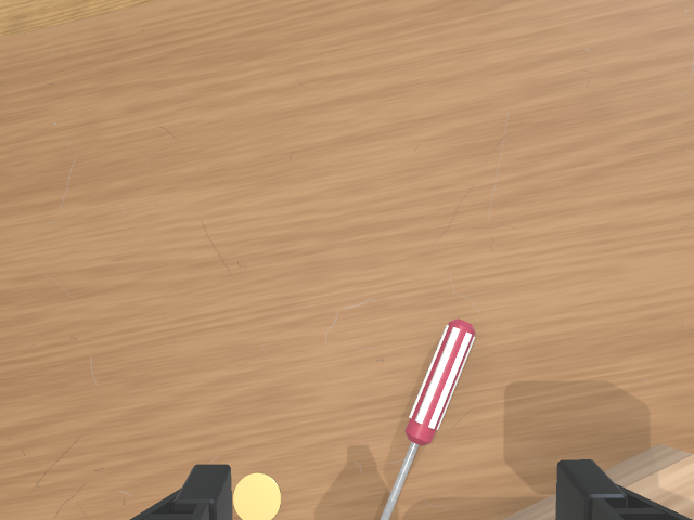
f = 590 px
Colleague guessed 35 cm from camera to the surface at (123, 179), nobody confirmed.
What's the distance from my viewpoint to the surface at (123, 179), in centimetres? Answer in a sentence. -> That's 34.7 cm.
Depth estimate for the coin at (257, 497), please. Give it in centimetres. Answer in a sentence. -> It's about 30.1 cm away.
